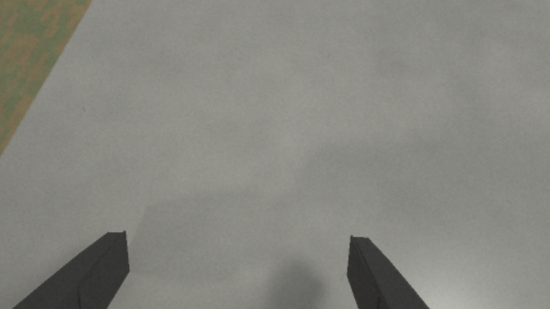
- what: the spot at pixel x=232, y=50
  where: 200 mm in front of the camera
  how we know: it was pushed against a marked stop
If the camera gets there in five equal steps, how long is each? It works out to 40 mm.
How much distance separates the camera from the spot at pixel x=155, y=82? The camera is separated from the spot at pixel x=155, y=82 by 182 mm.
